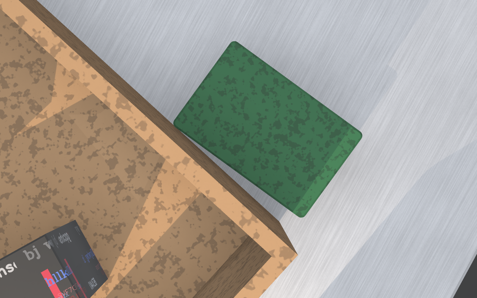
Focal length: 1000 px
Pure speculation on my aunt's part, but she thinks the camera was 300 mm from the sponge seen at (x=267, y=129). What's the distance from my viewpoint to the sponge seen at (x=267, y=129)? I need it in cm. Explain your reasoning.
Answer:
Real size ≈ 5.5 cm
Edges: (236, 172), (298, 86)
Size in the image = √((298 − 236)² + (172 − 86)²) = 106 px
Depth = focal length × real size / size in the image = 1000 × 5.5 / 106 = 51.9 cm
